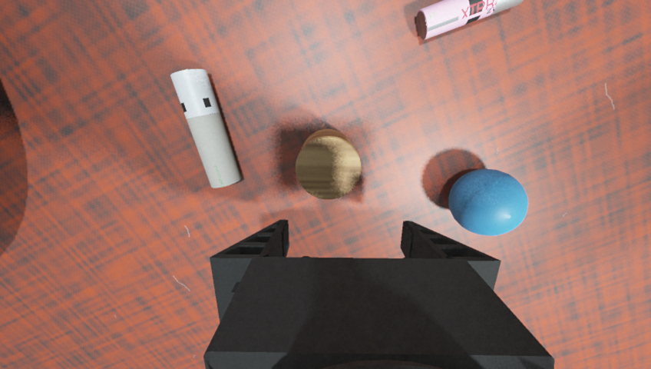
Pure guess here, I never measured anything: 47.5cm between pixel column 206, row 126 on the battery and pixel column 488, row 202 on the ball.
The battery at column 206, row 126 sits 13.7cm from the camera.
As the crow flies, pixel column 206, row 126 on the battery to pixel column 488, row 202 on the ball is 15.8cm.
